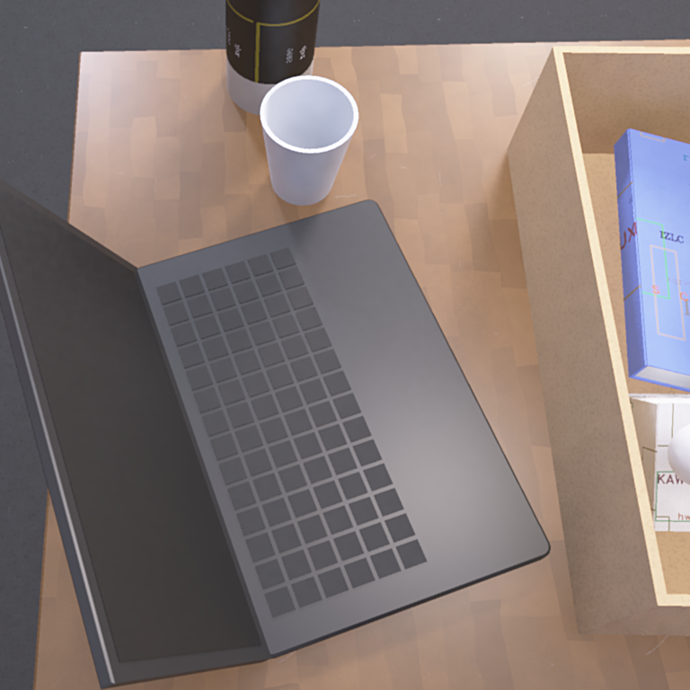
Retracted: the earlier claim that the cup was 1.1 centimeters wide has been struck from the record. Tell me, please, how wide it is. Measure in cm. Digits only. 7.1
